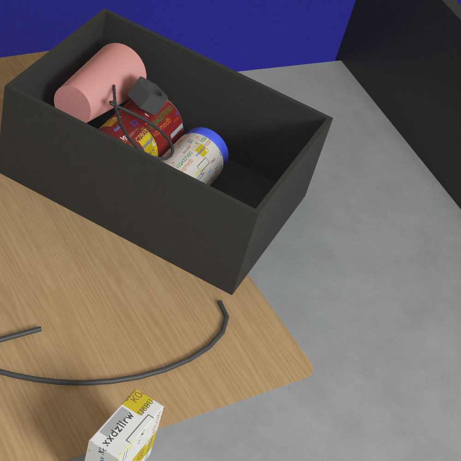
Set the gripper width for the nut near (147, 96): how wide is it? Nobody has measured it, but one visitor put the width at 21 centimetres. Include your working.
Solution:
Depth ≈ 120.2 cm
Opposite edges: (133, 85), (162, 106)
Size in pixels = √((162 − 133)² + (106 − 85)²) = 36 px
Focal length ≈ 1090 px
Actual size = depth × size in pixels ÷ focal length = 120.2 × 36 ÷ 1090 = 4.0 cm
